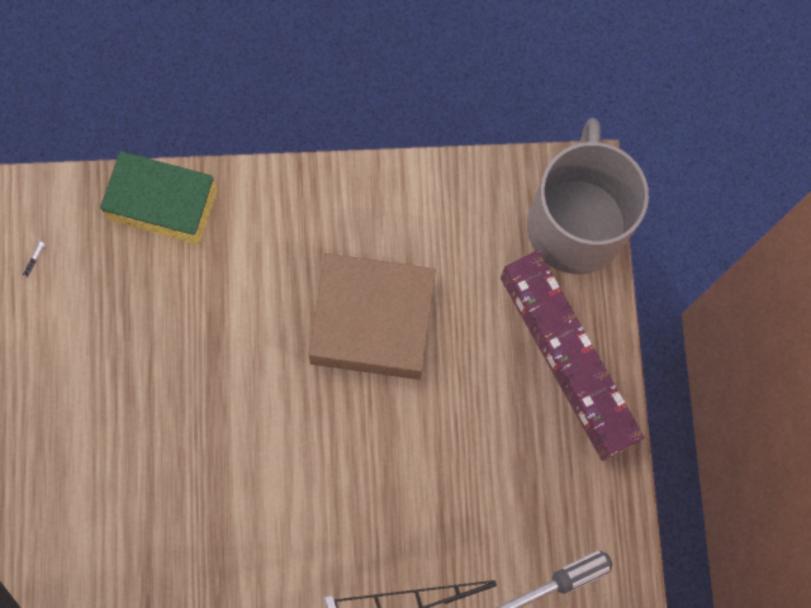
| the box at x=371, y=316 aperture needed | 9.8 centimetres |
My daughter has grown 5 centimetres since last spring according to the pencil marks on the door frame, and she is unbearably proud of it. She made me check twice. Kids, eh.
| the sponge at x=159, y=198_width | 6.2 centimetres |
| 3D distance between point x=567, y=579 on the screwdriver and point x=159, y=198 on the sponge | 48.3 centimetres |
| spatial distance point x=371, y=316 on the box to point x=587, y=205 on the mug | 23.2 centimetres |
